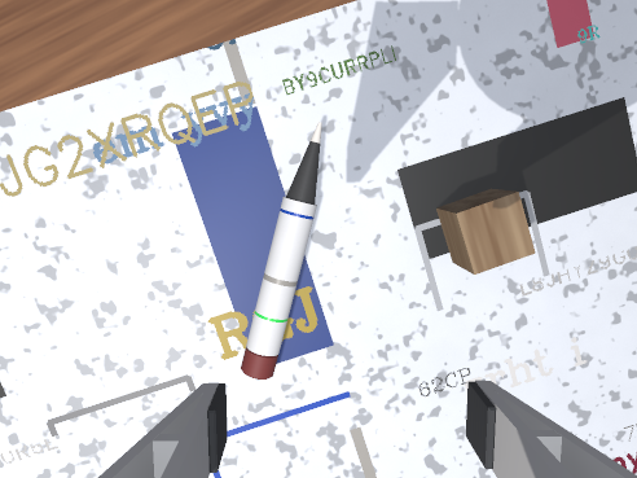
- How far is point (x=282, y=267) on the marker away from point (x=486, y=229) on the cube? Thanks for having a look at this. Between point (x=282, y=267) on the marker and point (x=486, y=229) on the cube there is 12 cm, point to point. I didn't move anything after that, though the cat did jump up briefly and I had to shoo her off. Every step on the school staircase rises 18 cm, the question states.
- 12 cm
